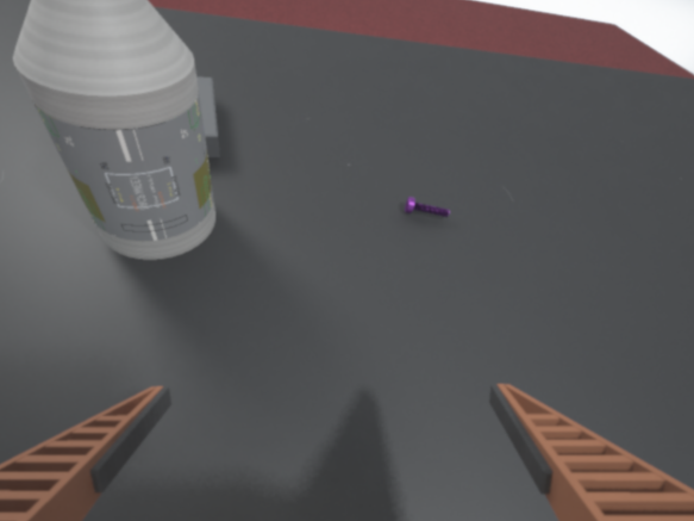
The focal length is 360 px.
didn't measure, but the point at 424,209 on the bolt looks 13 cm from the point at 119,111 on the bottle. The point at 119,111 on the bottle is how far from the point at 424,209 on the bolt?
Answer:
Around 18.3 cm.
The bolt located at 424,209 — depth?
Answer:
Around 25.2 cm.
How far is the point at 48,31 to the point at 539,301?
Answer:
Around 26.4 cm.
